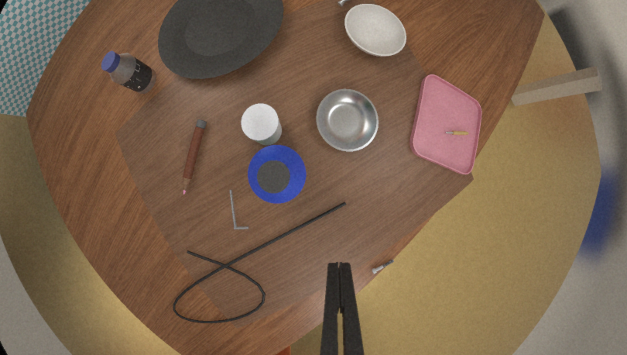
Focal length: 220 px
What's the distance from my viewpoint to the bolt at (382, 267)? 13.6 inches
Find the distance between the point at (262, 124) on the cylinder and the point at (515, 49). 27.2 inches
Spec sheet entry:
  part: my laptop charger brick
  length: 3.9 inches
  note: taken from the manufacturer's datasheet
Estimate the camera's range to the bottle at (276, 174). 7.8 inches
